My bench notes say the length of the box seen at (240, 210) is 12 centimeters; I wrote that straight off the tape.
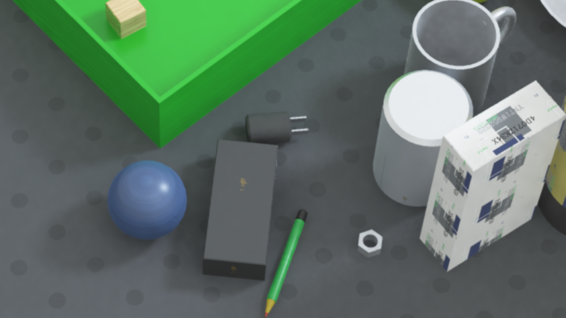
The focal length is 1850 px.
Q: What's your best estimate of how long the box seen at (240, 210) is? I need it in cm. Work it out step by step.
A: Physical span = 12.0 cm, as given
So the length is 12.0 cm.
